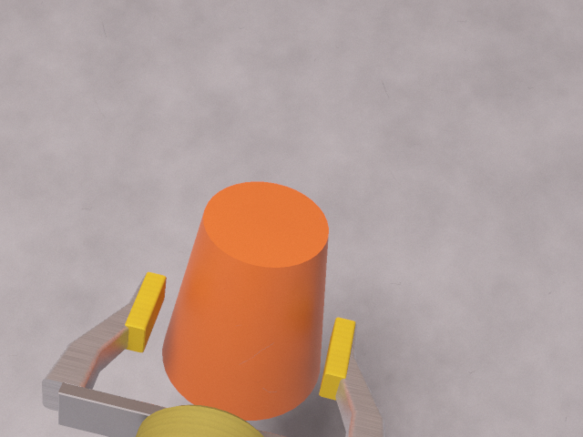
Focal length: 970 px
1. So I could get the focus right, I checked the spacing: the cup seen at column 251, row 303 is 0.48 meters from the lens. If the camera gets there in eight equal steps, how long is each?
0.06 meters
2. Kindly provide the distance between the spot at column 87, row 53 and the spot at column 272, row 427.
0.41 meters
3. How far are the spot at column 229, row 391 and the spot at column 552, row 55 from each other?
0.55 meters
